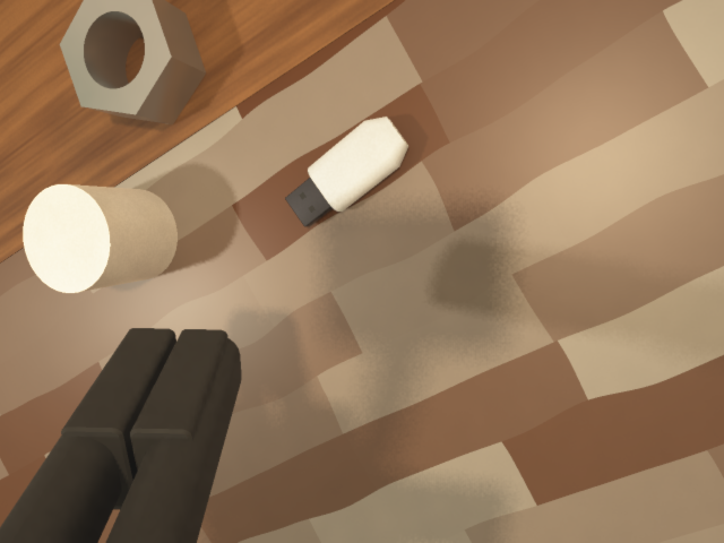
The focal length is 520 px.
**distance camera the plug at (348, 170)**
6.4 inches

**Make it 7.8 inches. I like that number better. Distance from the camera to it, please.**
6.4 inches

